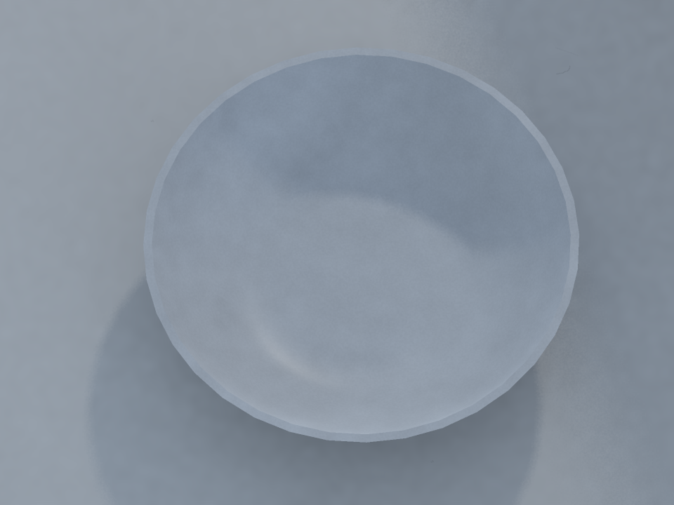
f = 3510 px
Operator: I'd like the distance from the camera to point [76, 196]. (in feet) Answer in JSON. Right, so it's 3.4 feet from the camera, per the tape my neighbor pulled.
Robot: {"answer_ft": 3.4}
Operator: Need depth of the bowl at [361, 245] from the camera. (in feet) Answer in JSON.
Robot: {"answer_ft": 3.4}
